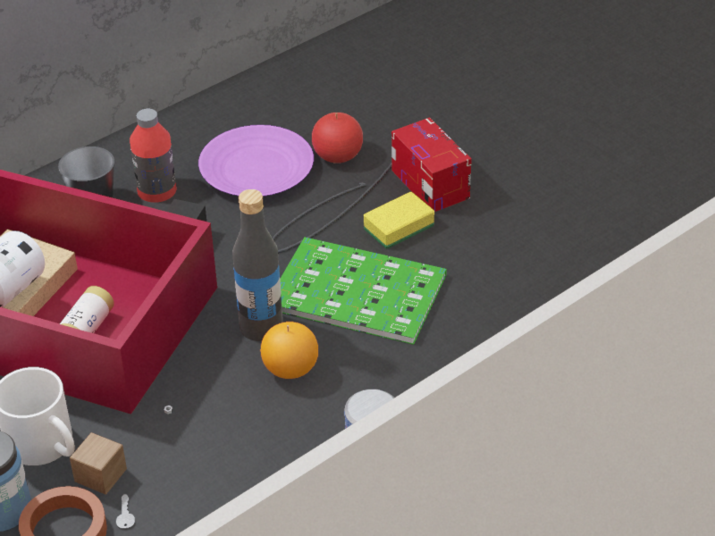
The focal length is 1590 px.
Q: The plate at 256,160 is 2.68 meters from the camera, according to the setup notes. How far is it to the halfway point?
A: 1.34 meters.
